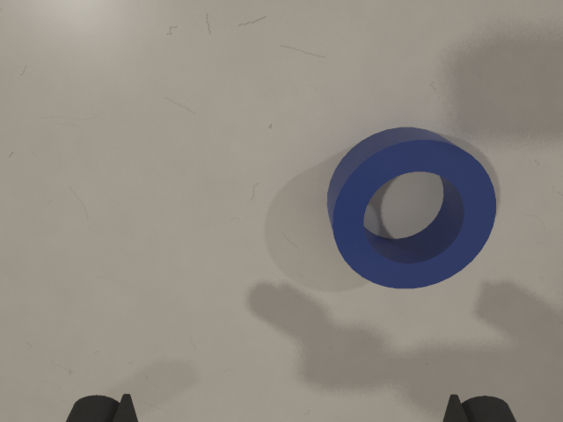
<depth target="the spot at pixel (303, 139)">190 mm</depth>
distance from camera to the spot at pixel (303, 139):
190 mm.
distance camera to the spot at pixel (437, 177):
196 mm.
